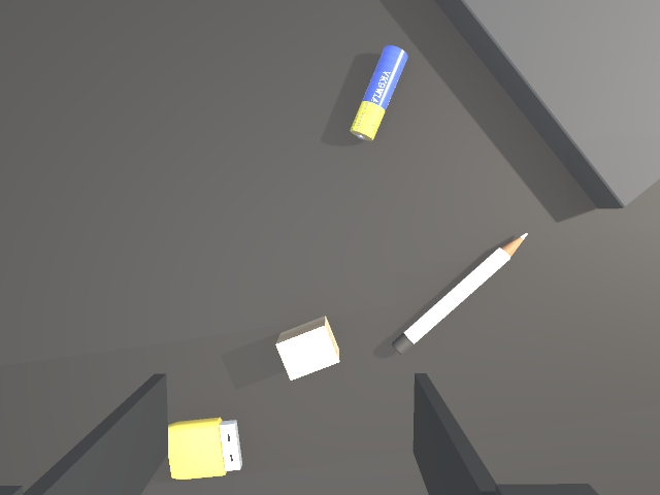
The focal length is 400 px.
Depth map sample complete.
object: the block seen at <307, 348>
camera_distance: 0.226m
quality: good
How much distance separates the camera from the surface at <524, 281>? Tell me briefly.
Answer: Depth: 0.244m.
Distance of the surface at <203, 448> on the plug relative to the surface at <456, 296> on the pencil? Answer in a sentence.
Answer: It comes to 0.178m.
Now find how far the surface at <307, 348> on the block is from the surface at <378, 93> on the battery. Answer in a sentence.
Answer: I get 0.147m.
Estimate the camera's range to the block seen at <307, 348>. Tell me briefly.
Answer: 0.226m.
